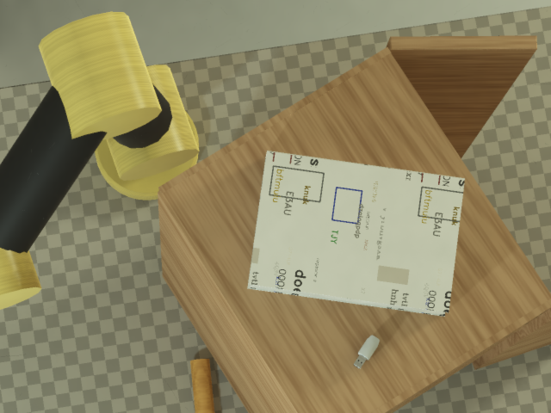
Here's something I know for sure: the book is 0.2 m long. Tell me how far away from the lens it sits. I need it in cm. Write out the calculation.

True size: about 20.0 cm (from the question)
Endpoints: (256, 219), (455, 247)
Size in pixels = sqrt((455 - 256)^2 + (247 - 219)^2) = 201 px
Focal length: about 1990 px
Distance = focal length * true size / size in pixels = 1990 * 20.0 / 201 = 198.0 cm
